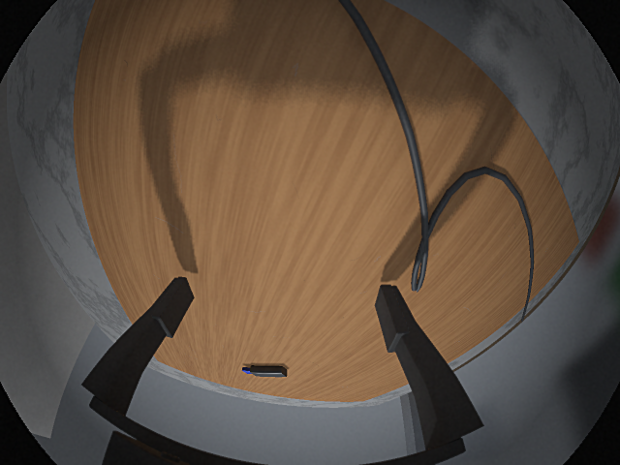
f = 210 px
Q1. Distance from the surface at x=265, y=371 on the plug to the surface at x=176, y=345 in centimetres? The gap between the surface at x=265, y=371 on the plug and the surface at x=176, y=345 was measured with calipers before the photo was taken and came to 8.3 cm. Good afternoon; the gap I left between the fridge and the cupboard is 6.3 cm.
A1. The surface at x=265, y=371 on the plug and the surface at x=176, y=345 are 8.3 cm apart.

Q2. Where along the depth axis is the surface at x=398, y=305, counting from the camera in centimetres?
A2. Along the camera's viewing axis, the surface at x=398, y=305 is 6.6 cm out.

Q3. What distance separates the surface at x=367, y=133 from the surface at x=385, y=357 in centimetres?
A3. Measured in 3D, the distance from the surface at x=367, y=133 to the surface at x=385, y=357 is 15.4 cm.

